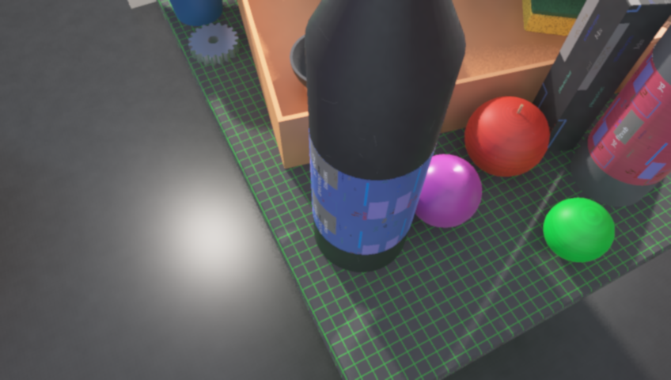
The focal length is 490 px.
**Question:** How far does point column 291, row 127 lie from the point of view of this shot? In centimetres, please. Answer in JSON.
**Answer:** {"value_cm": 45}

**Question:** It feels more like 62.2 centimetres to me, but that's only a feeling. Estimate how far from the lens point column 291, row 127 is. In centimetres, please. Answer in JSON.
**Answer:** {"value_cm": 45}

